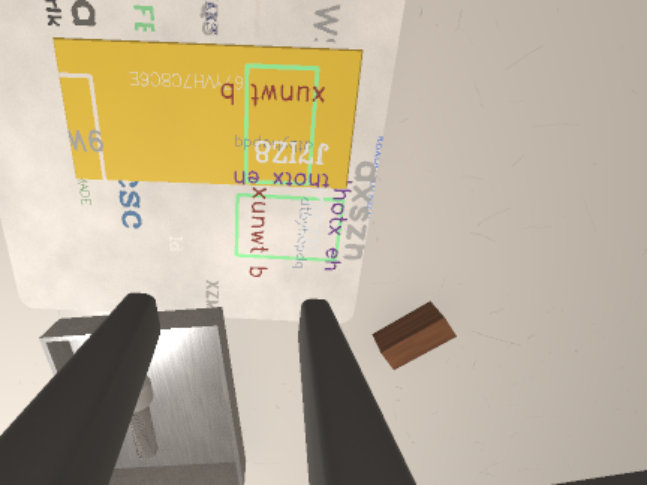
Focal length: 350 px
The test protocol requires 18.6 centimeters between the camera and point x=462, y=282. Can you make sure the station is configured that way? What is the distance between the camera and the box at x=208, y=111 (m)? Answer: 0.144
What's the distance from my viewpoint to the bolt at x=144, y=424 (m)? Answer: 0.237
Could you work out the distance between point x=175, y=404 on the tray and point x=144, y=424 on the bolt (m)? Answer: 0.026
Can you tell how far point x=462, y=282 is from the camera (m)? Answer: 0.259
